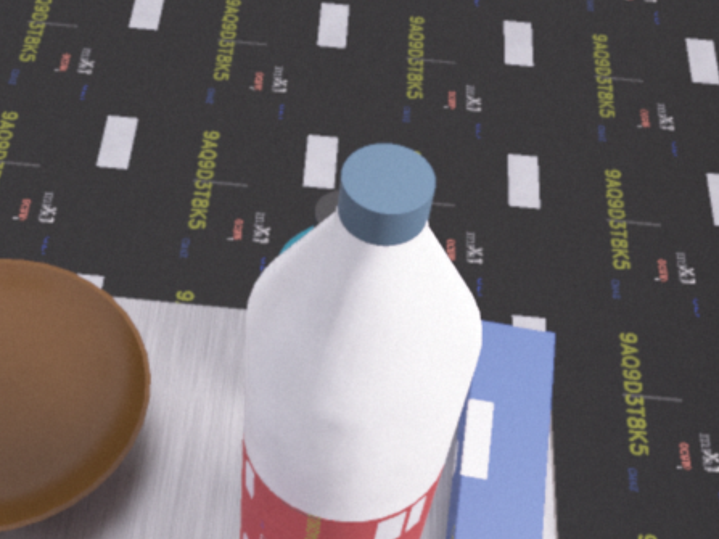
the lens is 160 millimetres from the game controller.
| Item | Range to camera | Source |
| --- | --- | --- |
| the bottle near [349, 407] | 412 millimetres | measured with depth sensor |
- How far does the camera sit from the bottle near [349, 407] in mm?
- 412 millimetres
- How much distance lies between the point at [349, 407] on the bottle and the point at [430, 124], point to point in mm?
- 1699 millimetres
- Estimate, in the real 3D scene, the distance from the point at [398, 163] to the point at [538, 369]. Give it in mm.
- 312 millimetres
